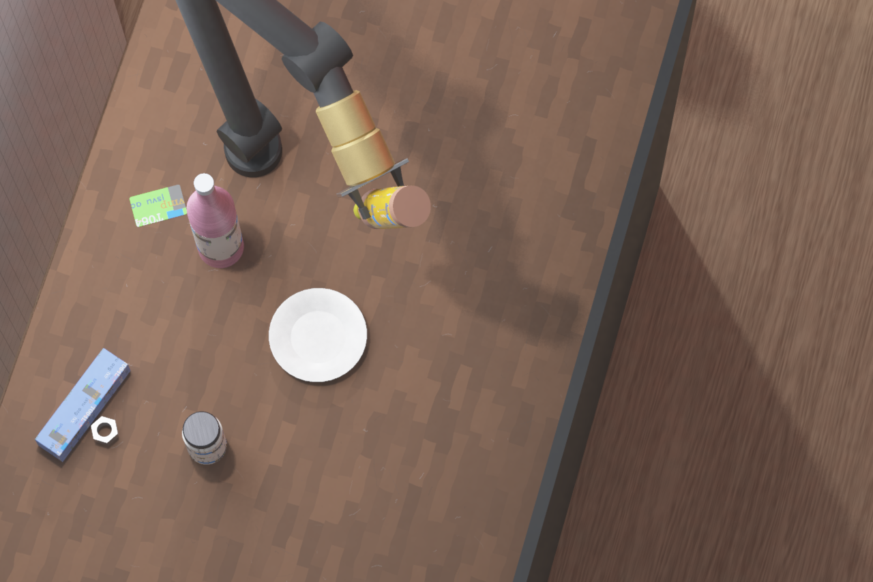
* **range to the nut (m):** 4.28
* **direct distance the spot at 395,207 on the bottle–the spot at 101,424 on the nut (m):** 0.68
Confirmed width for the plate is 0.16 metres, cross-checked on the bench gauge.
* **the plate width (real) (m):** 0.16
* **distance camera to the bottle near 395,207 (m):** 3.98
